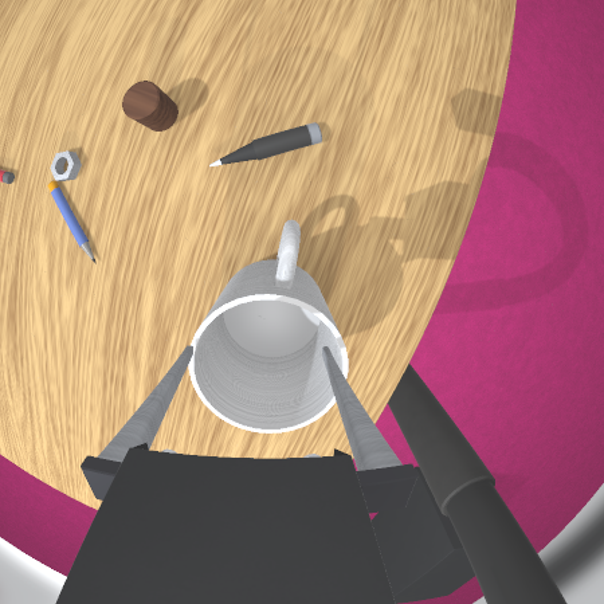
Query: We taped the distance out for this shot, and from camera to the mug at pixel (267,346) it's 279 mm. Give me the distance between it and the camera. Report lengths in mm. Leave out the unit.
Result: 279
